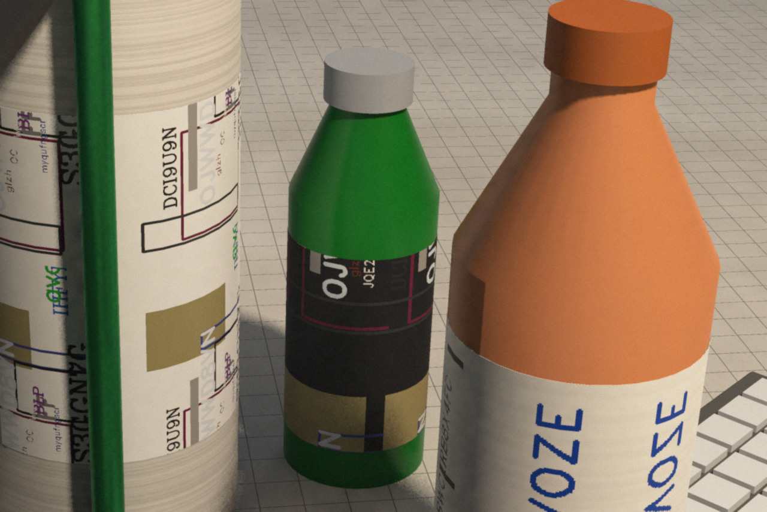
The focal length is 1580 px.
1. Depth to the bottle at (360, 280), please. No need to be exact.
53 cm
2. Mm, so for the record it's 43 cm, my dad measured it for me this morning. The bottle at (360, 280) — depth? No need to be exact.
43 cm
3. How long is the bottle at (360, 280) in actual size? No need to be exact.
13 cm
